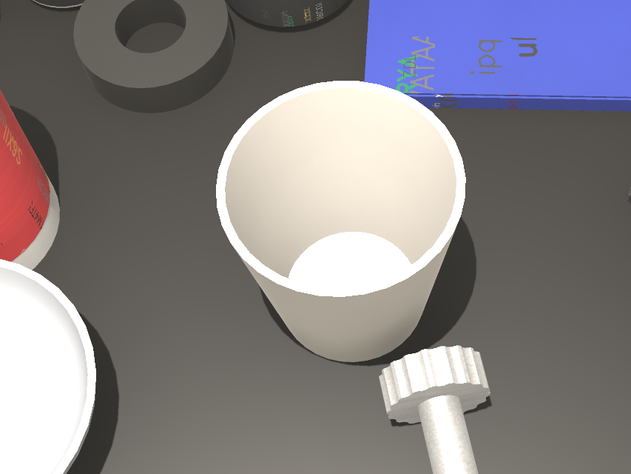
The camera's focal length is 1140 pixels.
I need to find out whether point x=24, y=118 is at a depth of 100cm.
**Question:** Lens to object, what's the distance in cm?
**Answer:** 51cm

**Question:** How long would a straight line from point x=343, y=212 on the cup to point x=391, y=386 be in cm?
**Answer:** 8.1cm

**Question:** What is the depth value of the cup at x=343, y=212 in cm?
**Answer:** 45.5cm

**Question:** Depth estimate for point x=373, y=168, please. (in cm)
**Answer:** 43.1cm

